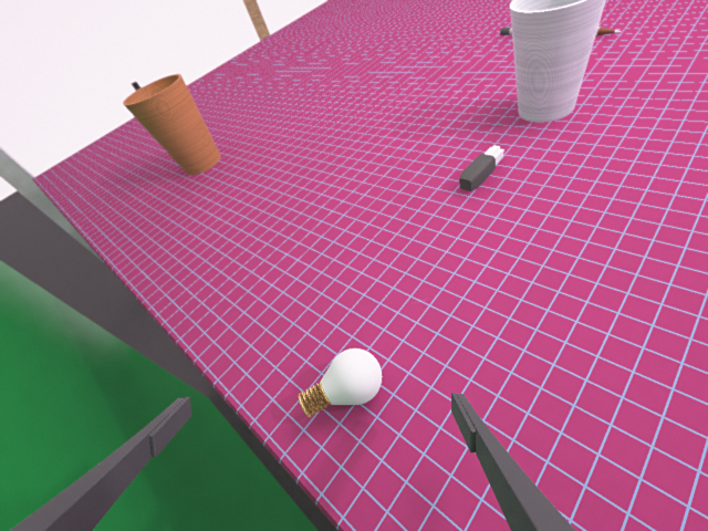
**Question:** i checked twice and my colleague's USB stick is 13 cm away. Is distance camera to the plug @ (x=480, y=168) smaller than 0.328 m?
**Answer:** yes

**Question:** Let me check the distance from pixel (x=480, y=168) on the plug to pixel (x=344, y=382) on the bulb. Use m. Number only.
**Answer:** 0.197

